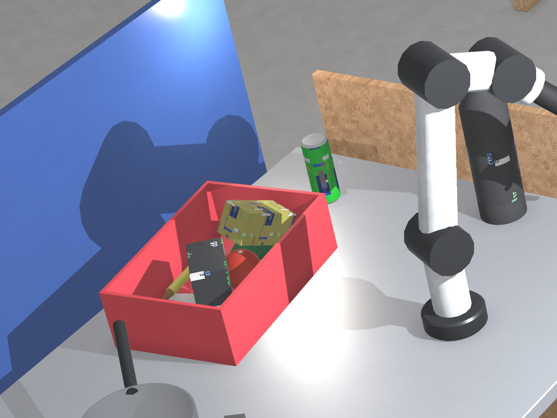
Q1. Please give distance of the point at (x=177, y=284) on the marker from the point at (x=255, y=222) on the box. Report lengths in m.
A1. Approximately 0.18 meters.

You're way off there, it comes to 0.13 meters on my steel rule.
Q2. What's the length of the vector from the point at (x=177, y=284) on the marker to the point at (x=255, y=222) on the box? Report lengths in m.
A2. 0.13 meters.

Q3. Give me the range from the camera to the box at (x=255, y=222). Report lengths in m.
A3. Approximately 2.99 meters.

